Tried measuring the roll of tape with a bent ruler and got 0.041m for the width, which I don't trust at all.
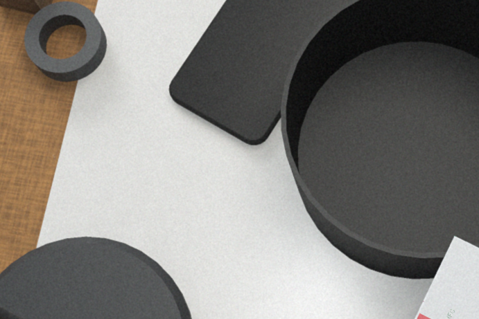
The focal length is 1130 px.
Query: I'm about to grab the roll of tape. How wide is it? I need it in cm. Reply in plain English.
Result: My estimate is 5.1 cm.
